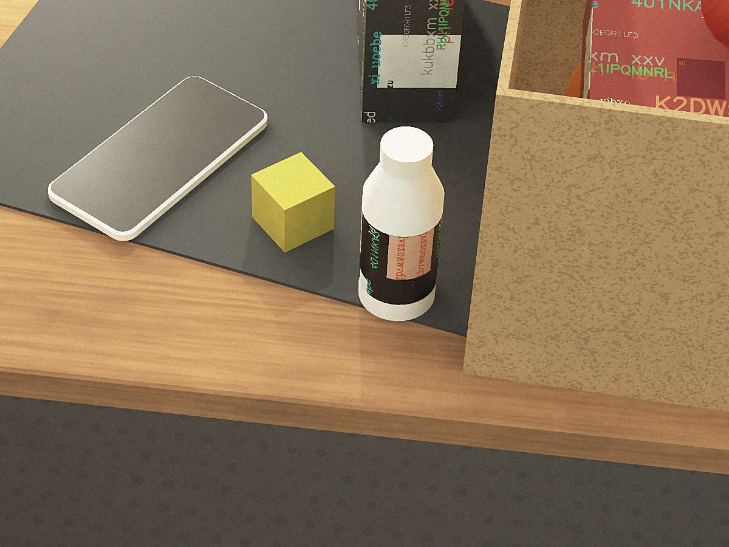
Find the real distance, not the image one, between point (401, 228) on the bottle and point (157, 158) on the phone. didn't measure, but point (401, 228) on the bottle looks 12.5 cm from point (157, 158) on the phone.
They're about 21.7 cm apart.

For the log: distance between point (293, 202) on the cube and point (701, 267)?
Looks like 26.6 cm.

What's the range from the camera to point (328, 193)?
About 100.8 cm.

